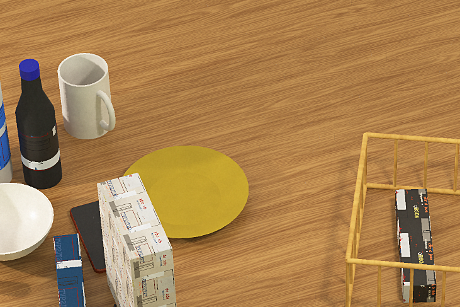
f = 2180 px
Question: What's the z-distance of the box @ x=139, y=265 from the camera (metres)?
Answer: 3 metres

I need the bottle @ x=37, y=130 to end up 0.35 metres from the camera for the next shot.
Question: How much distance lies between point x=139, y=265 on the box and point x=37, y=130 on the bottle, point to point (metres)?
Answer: 0.39 metres

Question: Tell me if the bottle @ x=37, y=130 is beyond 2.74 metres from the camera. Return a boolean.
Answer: True

